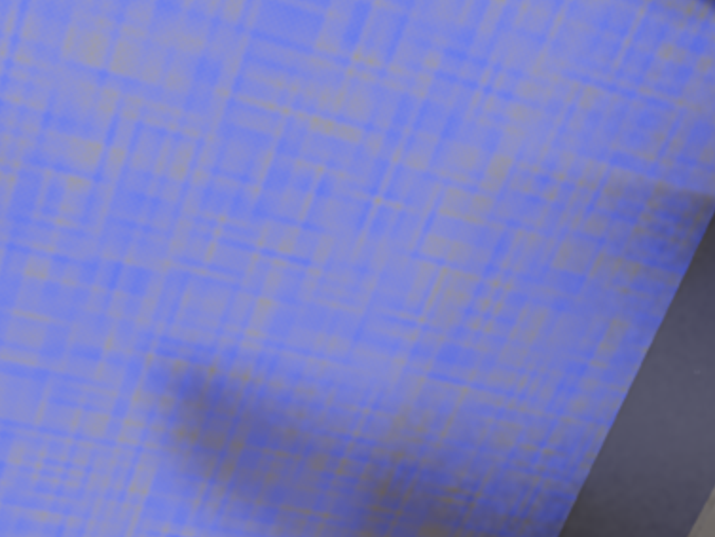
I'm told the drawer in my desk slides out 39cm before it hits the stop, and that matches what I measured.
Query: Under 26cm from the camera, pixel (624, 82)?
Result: Yep
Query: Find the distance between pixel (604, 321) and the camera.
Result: 19.4cm
